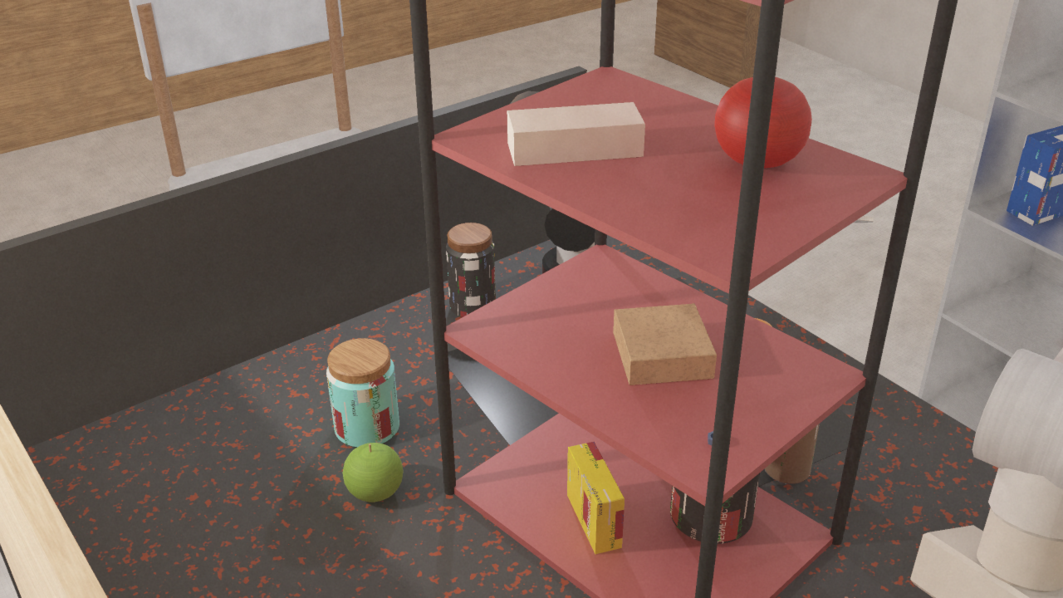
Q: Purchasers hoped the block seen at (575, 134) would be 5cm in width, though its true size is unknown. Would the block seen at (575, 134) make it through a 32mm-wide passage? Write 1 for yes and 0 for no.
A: 0
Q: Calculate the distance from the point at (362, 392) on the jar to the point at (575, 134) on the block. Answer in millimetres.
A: Roughly 460mm.
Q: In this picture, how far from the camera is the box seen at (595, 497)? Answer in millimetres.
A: Roughly 1120mm.
